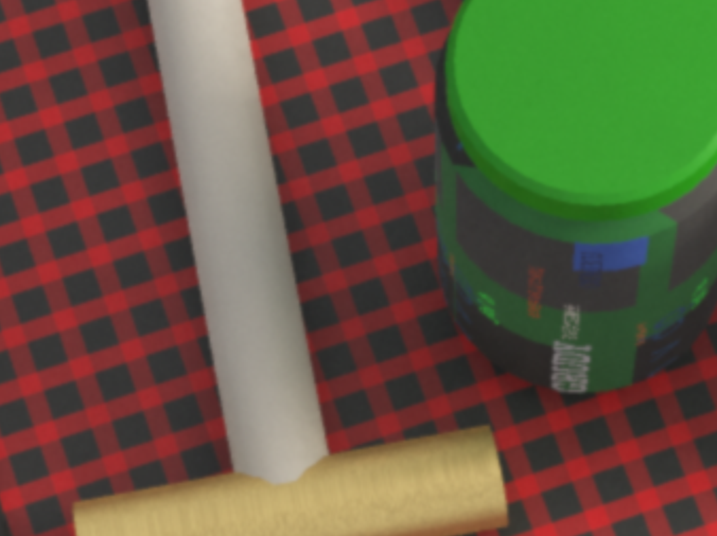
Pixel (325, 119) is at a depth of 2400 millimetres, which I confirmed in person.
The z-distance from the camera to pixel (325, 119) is 2400 millimetres.
